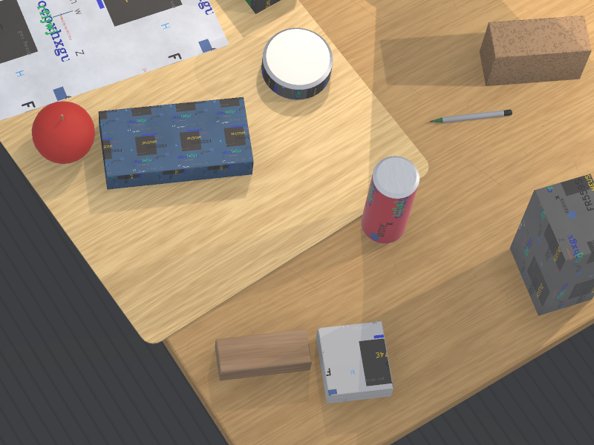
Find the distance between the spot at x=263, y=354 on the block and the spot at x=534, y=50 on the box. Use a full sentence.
Taking depth into account, the spot at x=263, y=354 on the block and the spot at x=534, y=50 on the box are 0.5 m apart.

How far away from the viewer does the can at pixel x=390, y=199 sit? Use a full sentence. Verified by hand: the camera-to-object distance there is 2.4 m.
Along the camera's viewing axis, the can at pixel x=390, y=199 is 2.4 m out.

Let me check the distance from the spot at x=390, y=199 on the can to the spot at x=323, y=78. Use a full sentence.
From the spot at x=390, y=199 on the can to the spot at x=323, y=78 it is 0.25 m.

